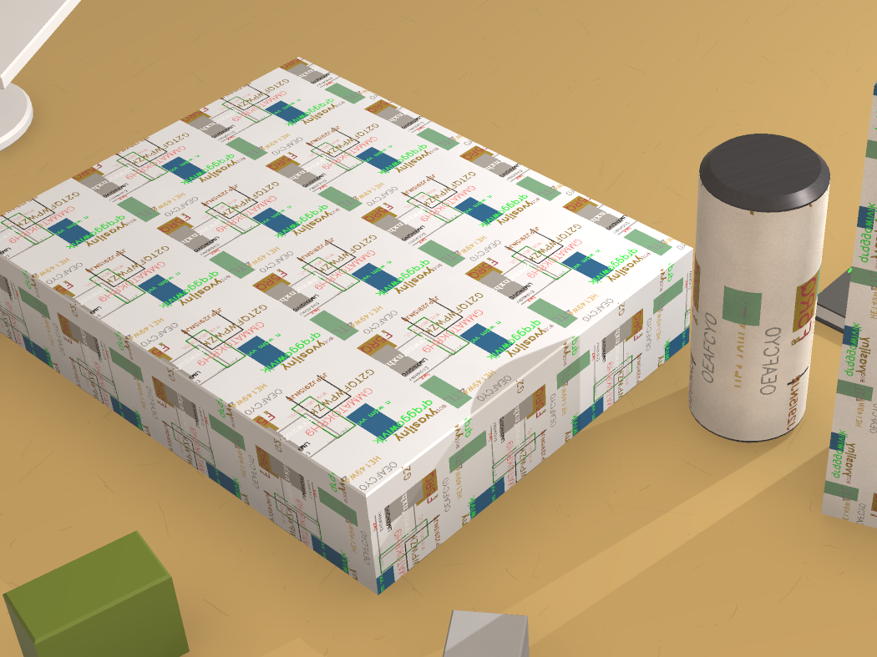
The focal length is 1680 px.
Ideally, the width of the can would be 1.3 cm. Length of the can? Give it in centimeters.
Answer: The overall length of the can works out to 13.8 cm.
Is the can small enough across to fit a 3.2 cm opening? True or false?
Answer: False.
